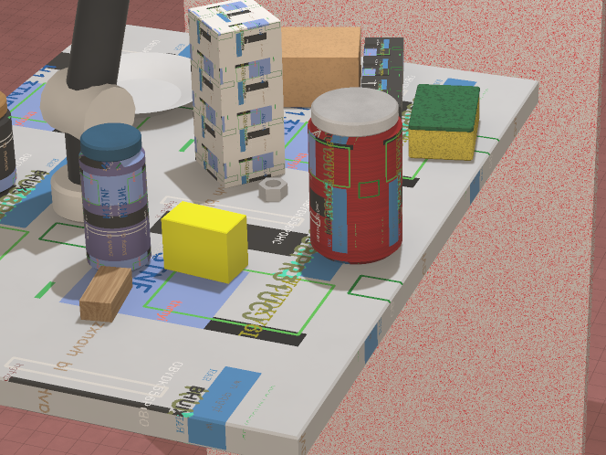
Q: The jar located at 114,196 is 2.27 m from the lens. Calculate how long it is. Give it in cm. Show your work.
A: Distance from the camera: about 227.0 cm (as stated)
Endpoints: (109, 123), (120, 266)
Size in pixels = sqrt((120 - 109)^2 + (266 - 123)^2) = 143 px
Focal length: about 2010 px
True size = distance from the camera * size in pixels / focal length = 227.0 * 143 / 2010 = 16.1 cm
